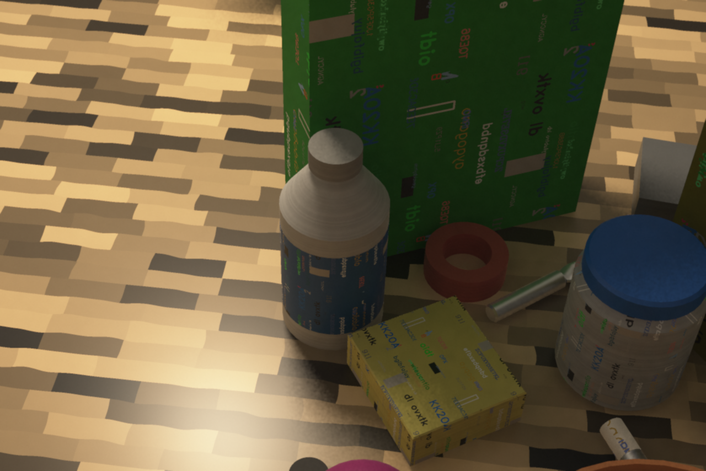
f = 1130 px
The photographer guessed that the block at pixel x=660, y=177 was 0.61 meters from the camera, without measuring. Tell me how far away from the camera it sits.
0.77 meters from the camera.
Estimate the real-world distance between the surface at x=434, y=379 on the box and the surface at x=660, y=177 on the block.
Roughly 0.24 meters in a straight line.
